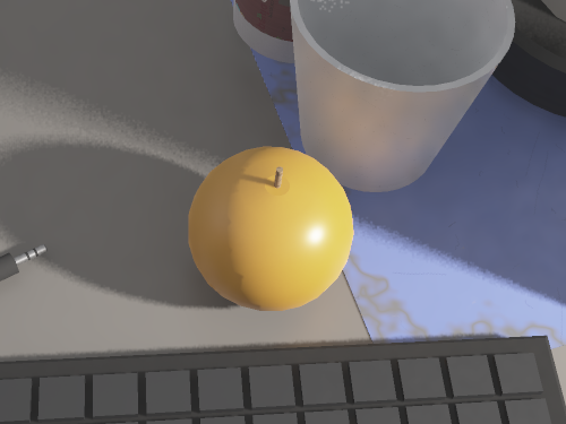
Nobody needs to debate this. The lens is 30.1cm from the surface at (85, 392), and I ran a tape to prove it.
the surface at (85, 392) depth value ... 30.1cm
